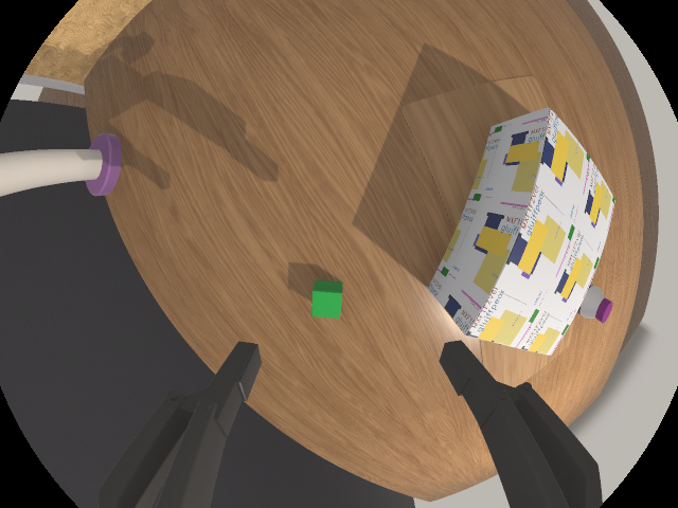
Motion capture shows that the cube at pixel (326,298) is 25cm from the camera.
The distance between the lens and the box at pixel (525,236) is 14.9cm.
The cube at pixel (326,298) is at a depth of 25cm.
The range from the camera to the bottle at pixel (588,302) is 19.7cm.
